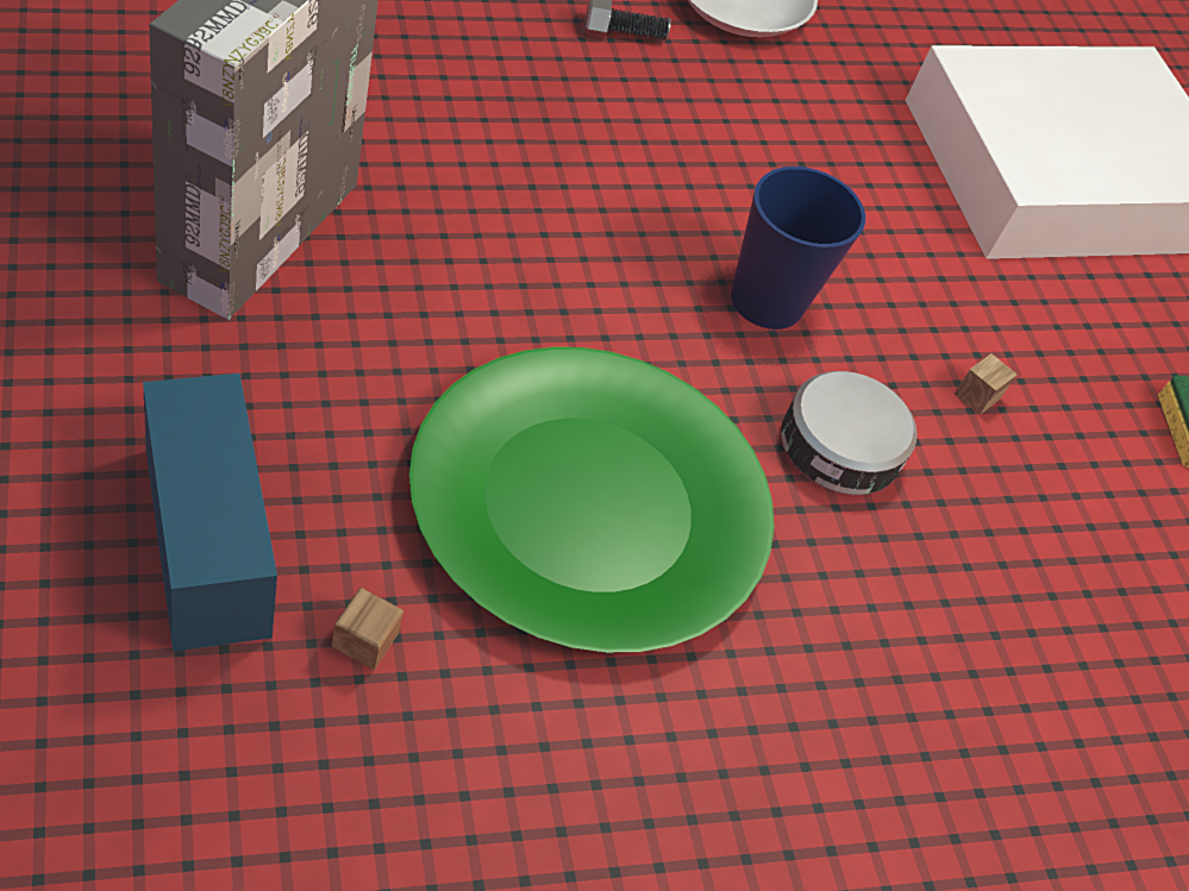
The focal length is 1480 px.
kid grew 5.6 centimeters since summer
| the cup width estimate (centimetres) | 6.9 |
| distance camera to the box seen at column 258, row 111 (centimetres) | 89.9 |
